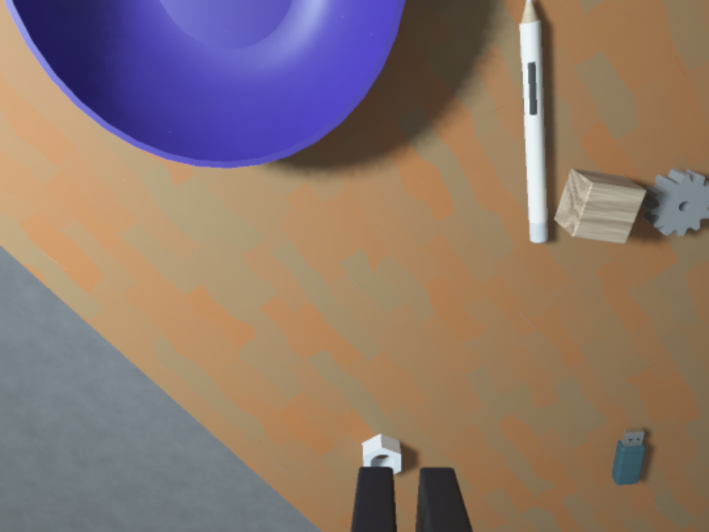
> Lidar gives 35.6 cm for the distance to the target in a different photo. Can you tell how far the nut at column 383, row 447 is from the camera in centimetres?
36.5 cm
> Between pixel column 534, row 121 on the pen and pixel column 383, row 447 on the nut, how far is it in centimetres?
22.4 cm
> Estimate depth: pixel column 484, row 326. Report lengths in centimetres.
34.3 cm
